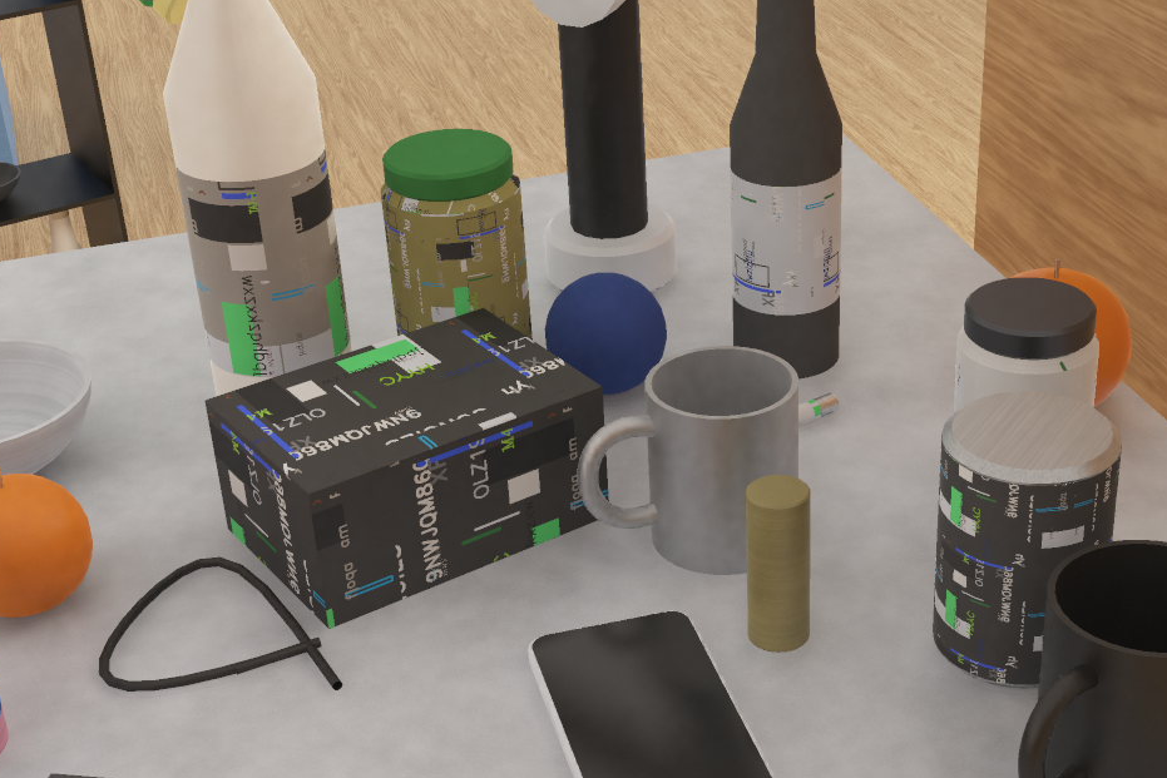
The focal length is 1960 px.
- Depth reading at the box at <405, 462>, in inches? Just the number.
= 35
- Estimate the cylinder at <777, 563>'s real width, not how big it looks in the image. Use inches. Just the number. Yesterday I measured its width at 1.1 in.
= 1.1
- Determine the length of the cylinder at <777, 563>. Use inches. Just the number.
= 3.3
